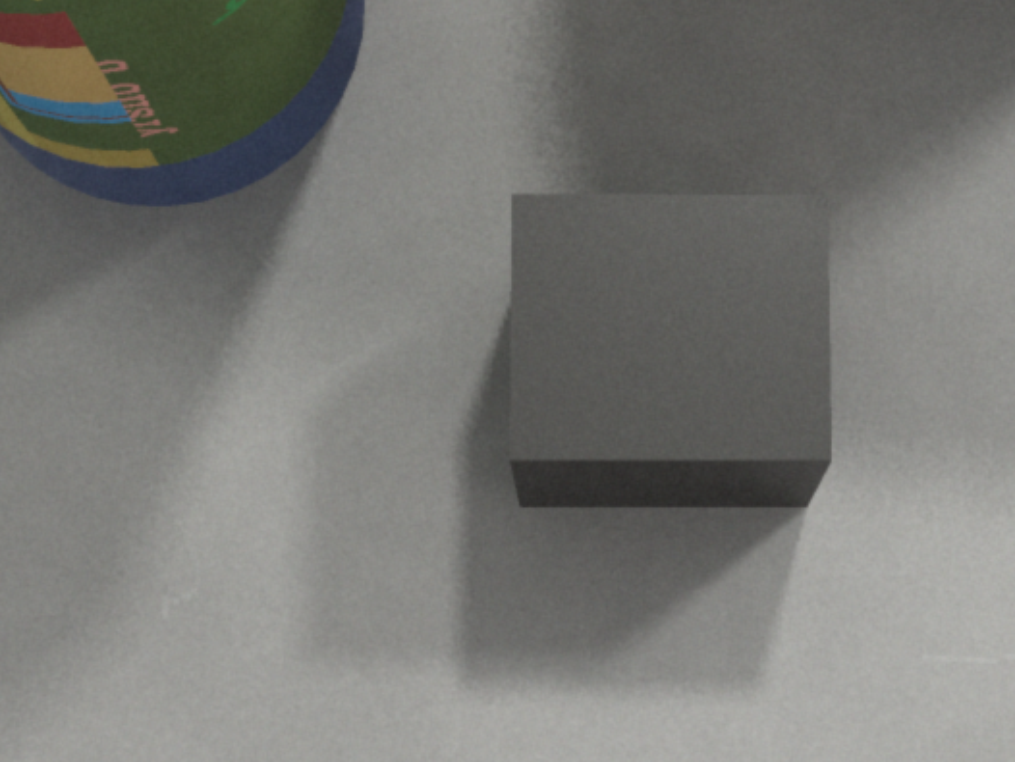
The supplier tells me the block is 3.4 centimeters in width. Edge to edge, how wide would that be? 3.4 centimeters
